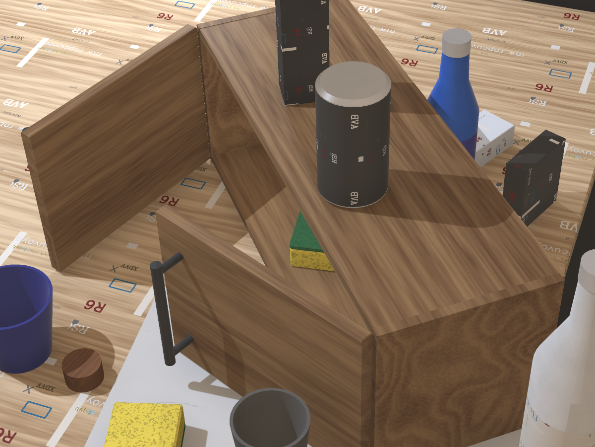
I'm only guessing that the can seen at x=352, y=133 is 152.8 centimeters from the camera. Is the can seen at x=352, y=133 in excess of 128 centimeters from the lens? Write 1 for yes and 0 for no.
0

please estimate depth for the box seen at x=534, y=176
128.7 centimeters.

